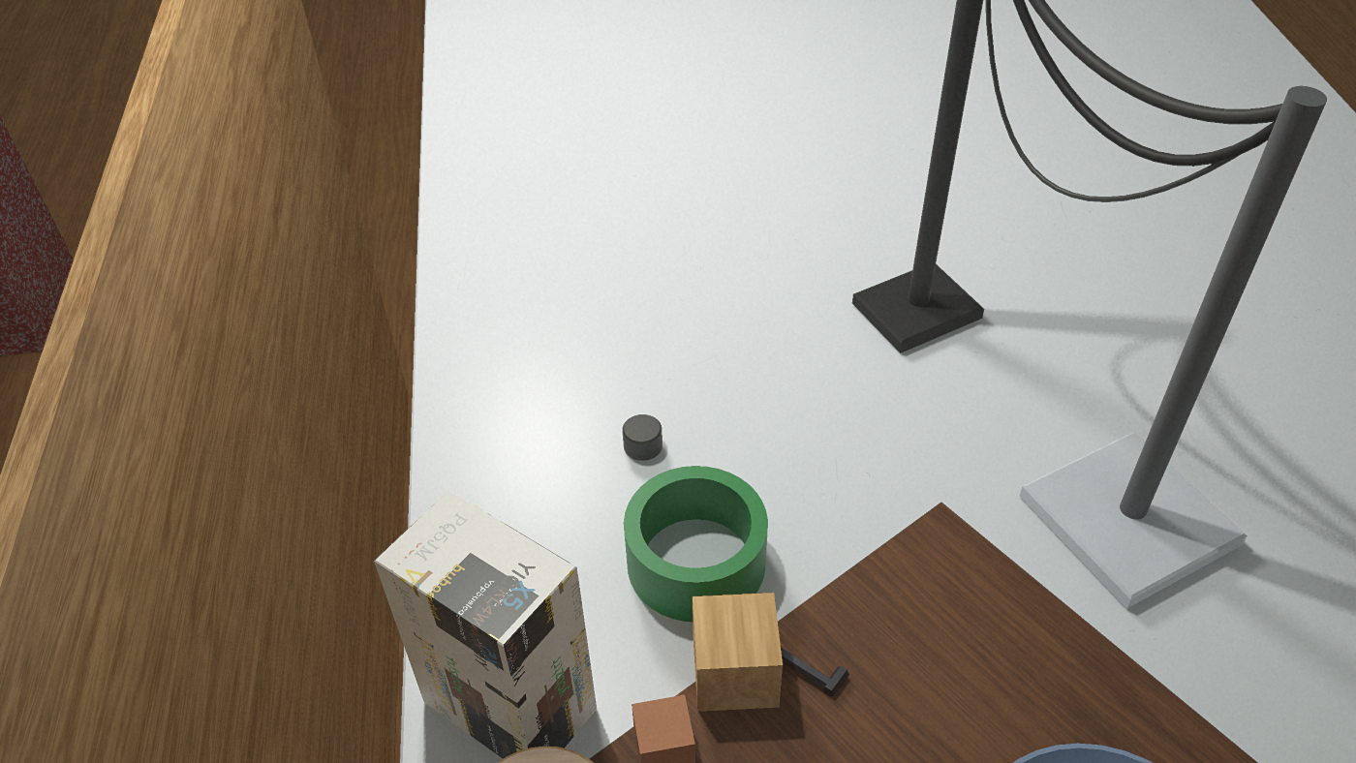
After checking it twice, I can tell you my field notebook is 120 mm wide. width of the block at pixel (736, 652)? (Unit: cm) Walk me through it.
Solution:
Depth ≈ 73.2 cm
Opposite edges: (695, 654), (780, 649)
Apparent span = √((780 − 695)² + (654 − 649)²) = 85 px
Focal length ≈ 1190 px
Actual span = depth × apparent span / focal length = 73.2 × 85 / 1190 = 5.2 cm
